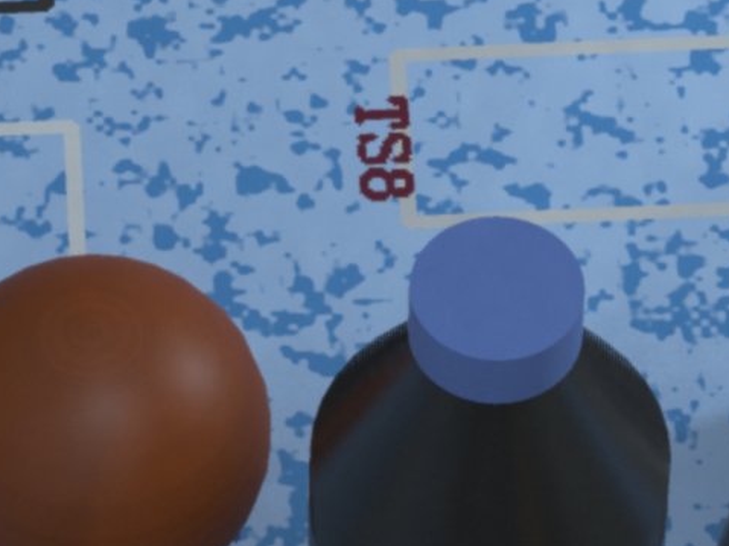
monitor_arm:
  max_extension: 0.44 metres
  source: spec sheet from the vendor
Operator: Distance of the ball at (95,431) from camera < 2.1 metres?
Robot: Yep
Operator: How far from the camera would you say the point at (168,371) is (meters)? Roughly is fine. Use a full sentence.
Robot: The z-distance from the camera to the point at (168,371) is 1.4 metres.
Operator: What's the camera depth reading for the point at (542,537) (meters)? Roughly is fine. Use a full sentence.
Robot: The camera is separated from the point at (542,537) by 1.3 metres.
